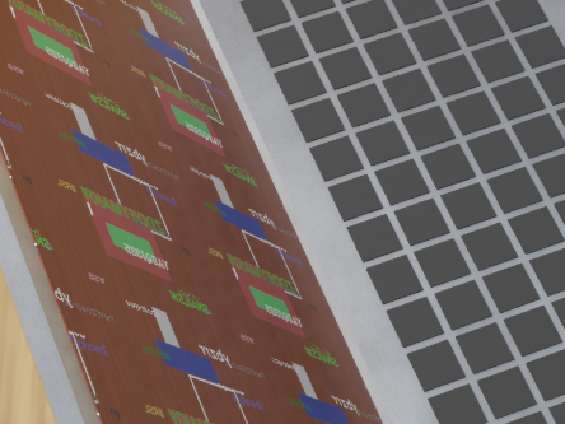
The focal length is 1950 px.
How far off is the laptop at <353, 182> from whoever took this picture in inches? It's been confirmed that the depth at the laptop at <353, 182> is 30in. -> 30in
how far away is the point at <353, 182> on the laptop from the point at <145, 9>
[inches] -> 4in
